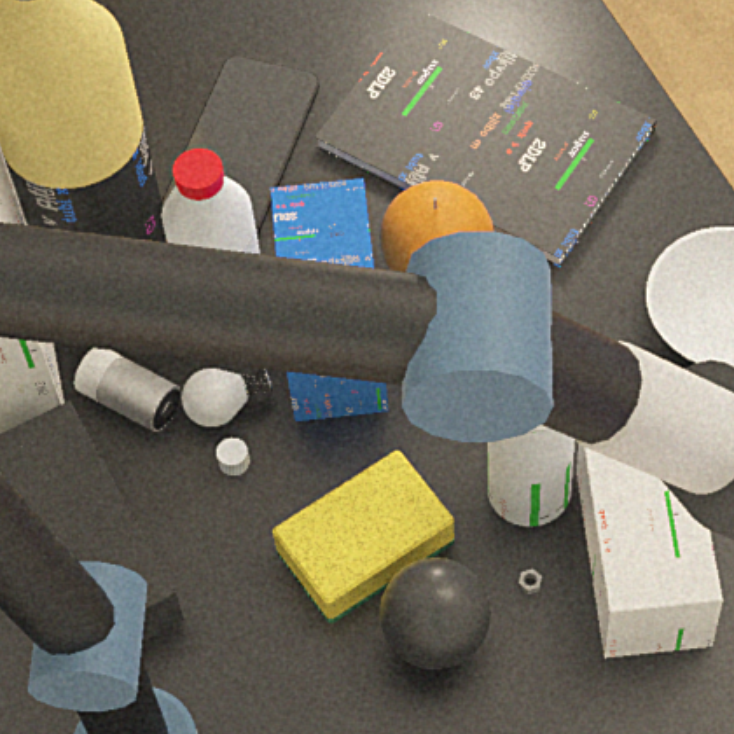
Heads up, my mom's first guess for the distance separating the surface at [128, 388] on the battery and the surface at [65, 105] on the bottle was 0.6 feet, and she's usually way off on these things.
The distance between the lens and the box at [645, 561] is 4 feet.
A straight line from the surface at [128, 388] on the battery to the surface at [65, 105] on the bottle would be 0.7 feet long.
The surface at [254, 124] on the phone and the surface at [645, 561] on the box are 1.5 feet apart.
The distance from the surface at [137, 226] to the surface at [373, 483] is 0.7 feet.
